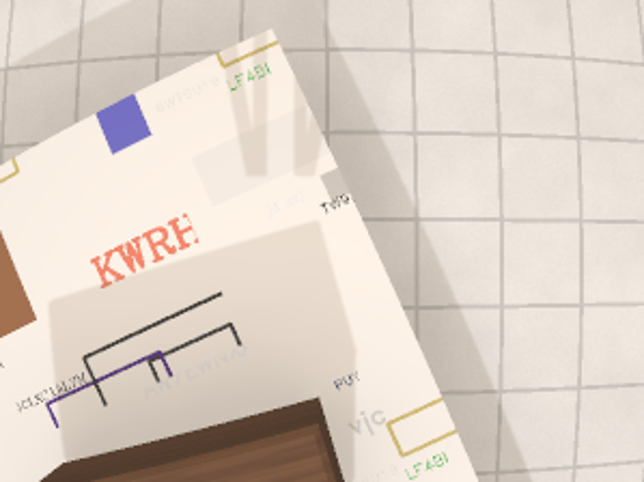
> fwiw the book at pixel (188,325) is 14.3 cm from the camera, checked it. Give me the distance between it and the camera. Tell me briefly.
Depth: 14.3 cm.
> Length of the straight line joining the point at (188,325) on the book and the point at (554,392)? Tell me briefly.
Straight line: 9.5 cm.
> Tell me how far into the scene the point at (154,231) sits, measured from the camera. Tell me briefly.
The camera is 14.4 cm from the point at (154,231).
